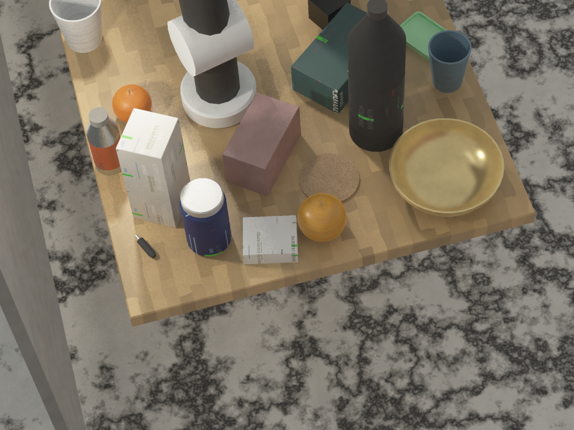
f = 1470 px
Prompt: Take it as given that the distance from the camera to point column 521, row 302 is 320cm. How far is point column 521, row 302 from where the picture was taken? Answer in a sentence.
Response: It's 320cm, as stated.

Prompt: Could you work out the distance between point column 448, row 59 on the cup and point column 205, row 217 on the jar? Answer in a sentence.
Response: It comes to 57cm.

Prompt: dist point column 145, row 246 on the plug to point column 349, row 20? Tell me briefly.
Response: Straight line: 55cm.

